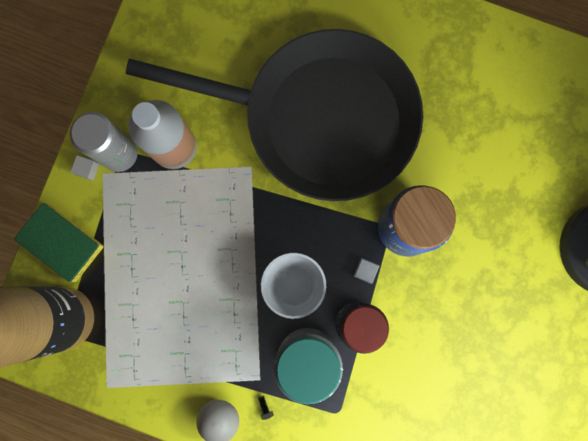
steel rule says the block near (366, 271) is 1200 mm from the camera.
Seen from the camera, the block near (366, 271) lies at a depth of 1200 mm.
